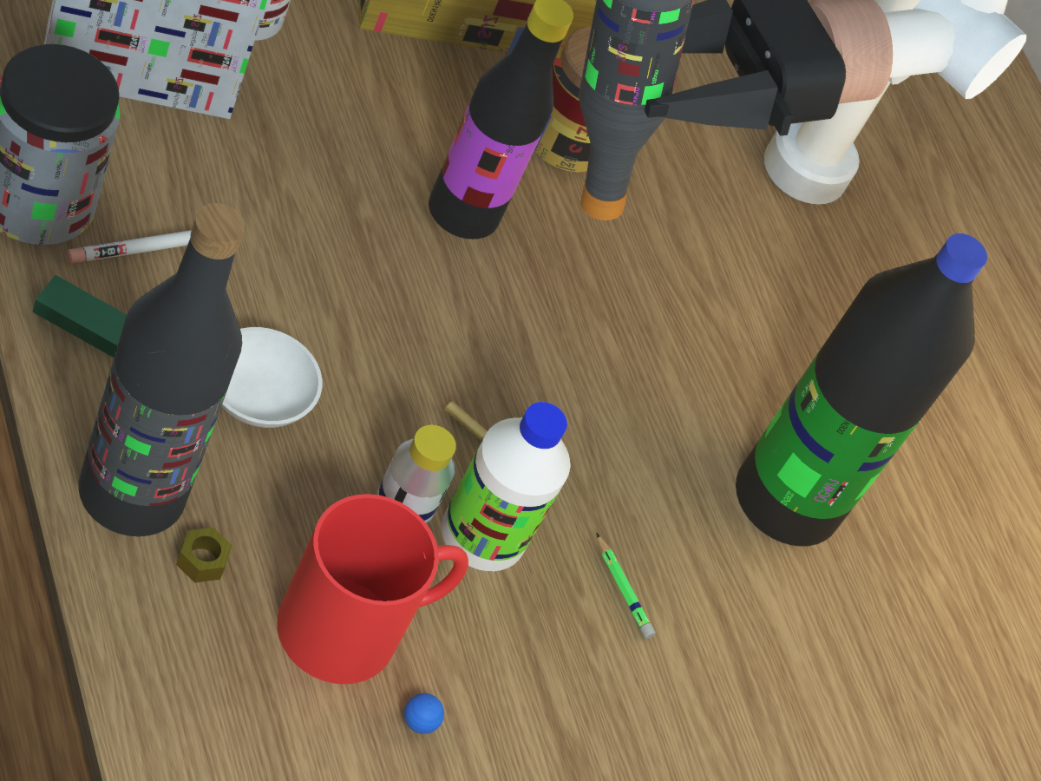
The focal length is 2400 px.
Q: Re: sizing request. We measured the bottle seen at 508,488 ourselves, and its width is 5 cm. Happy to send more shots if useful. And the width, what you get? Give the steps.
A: Actual size = 5.0 cm (your figure)
Answer: 5.0 cm
